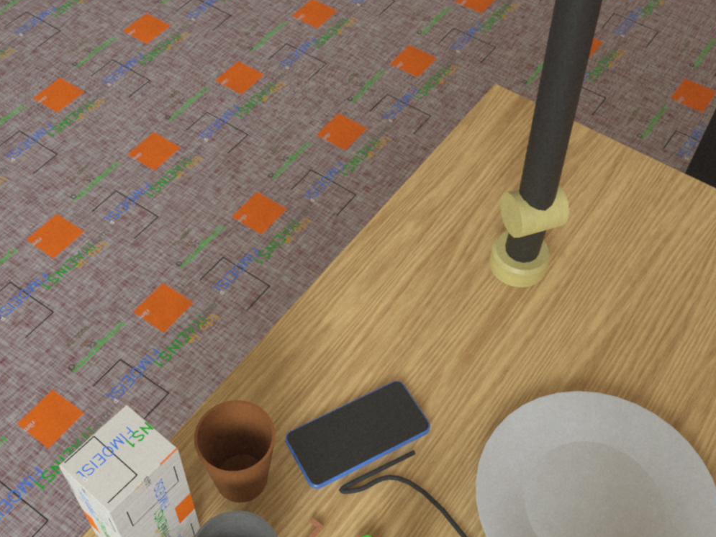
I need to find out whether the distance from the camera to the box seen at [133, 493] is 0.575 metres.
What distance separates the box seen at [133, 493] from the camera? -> 0.787 metres
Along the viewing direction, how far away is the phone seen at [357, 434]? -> 1.03 metres
